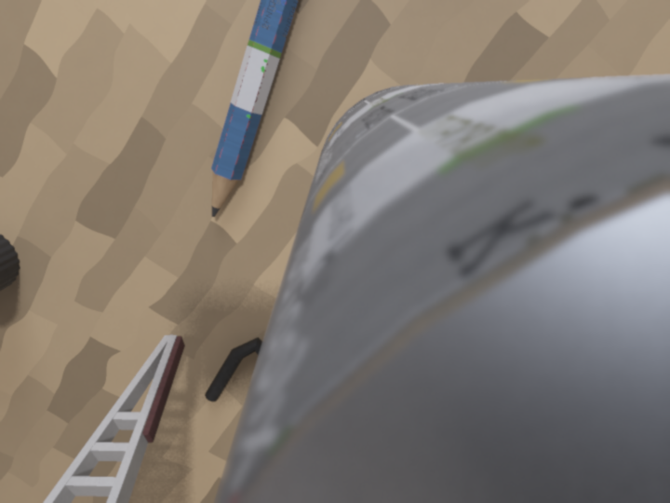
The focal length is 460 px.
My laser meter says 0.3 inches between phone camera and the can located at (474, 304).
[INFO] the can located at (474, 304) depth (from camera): 0.3 inches
